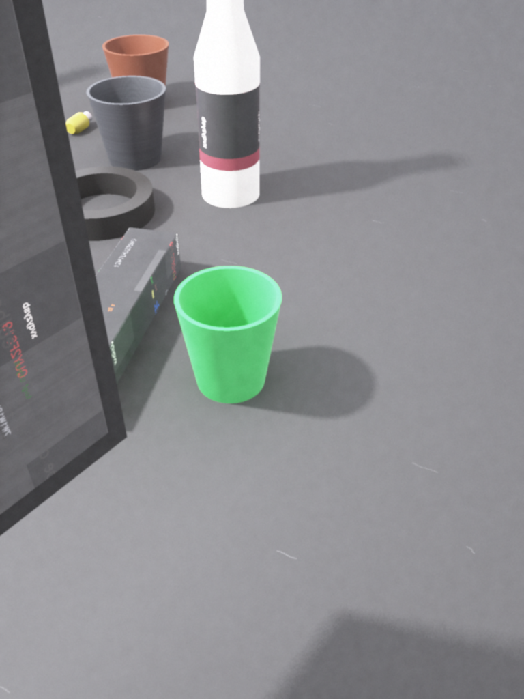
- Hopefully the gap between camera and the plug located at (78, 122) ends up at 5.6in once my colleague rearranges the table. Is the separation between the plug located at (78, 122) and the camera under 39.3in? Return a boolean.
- True
